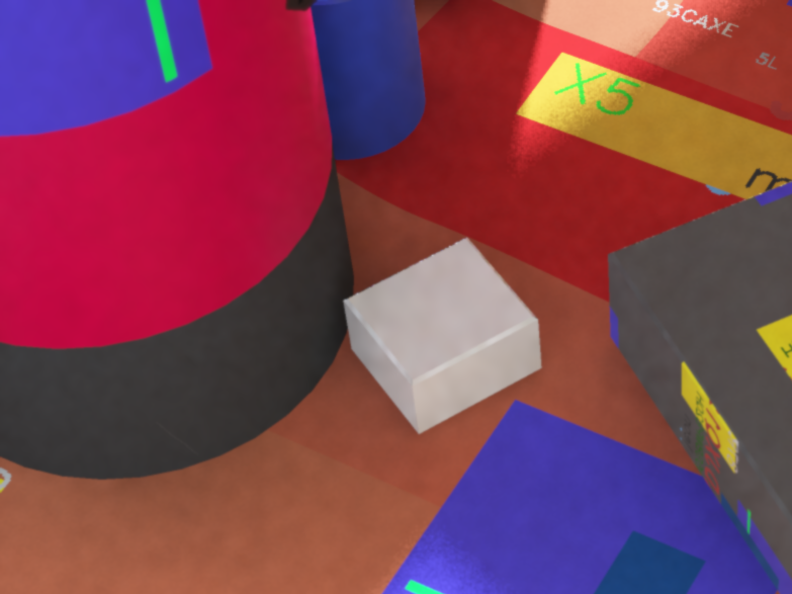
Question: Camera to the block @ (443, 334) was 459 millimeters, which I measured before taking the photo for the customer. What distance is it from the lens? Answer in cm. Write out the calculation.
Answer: Depth ≈ 45.9 cm, as given
There's nothing to calculate: the depth is 45.9 cm.
